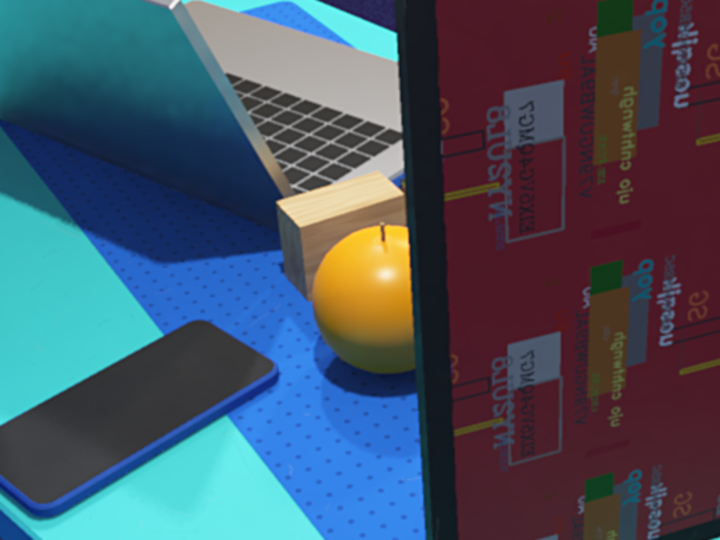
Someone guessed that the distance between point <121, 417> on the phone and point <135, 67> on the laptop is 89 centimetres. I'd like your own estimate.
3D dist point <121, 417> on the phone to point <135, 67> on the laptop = 20.4 centimetres.
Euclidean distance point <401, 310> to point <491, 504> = 25.8 centimetres.
